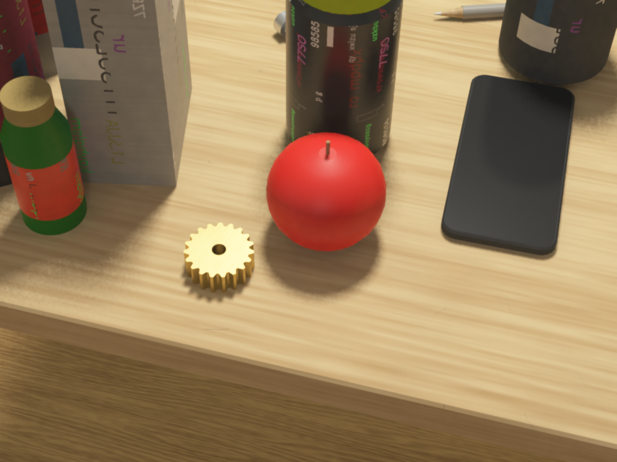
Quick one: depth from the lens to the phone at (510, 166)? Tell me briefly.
About 756 mm.
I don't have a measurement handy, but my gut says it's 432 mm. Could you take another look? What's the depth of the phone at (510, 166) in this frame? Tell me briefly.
I'd say 756 mm.
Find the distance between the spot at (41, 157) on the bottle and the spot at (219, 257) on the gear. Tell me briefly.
123 mm or so.
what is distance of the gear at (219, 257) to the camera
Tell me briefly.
Roughly 692 mm from the viewpoint.
